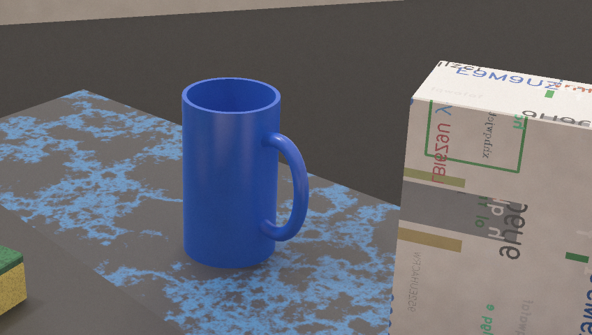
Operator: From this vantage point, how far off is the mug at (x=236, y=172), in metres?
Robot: About 0.653 metres.
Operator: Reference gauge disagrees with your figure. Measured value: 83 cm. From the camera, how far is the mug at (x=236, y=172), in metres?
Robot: 0.83 metres.
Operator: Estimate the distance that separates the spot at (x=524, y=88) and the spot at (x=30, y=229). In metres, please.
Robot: About 0.493 metres.
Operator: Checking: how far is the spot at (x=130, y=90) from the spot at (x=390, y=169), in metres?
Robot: About 1.171 metres.
